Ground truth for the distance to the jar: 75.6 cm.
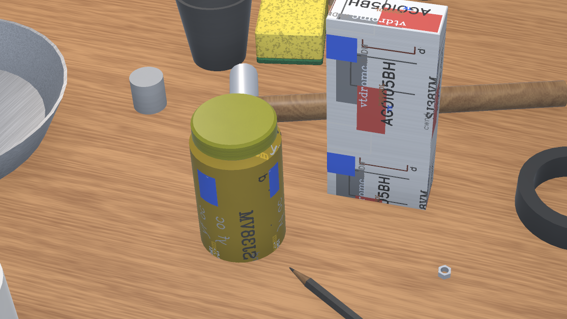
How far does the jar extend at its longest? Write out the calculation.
Distance from the camera ≈ 75.6 cm (from the question)
Edge pixels: (229, 93), (250, 261)
Size in the image = √((250 − 229)² + (261 − 93)²) = 169 px
Focal length ≈ 980 px
Real size = distance from the camera × size in the image / focal length = 75.6 × 169 / 980 = 13.0 cm
